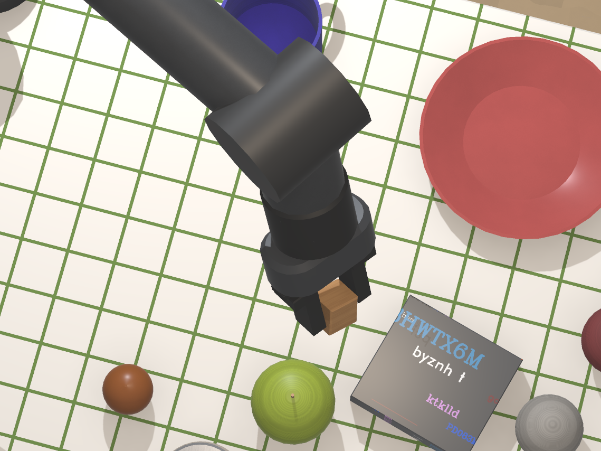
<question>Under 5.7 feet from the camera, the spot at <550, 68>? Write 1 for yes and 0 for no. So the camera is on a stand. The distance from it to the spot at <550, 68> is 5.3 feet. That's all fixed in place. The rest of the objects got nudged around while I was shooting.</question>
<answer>1.</answer>
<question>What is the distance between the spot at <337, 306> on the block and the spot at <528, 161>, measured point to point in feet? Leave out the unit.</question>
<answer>0.7</answer>
